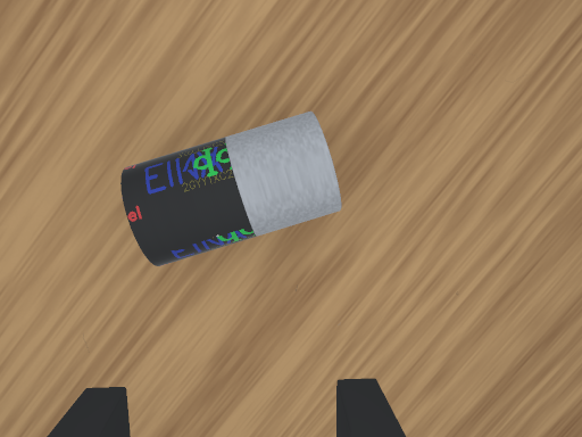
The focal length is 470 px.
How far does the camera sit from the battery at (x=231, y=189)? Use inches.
Approx. 5.3 inches.
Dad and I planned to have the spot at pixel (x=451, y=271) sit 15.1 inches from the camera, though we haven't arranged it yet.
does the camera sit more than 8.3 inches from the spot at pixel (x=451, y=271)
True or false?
False.
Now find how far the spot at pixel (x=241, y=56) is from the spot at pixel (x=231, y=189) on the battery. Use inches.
Approx. 2.1 inches.
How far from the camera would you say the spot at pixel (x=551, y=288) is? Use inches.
Approx. 7.2 inches.
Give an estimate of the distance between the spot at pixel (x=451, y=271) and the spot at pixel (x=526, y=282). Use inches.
Approx. 1.2 inches.
